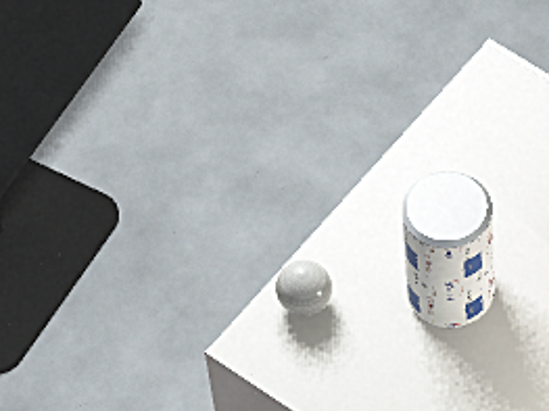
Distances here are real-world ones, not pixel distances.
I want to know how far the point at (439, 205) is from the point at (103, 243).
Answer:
approximately 0.85m
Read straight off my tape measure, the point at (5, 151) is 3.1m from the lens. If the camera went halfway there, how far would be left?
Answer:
1.55m
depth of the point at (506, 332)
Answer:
approximately 2.47m
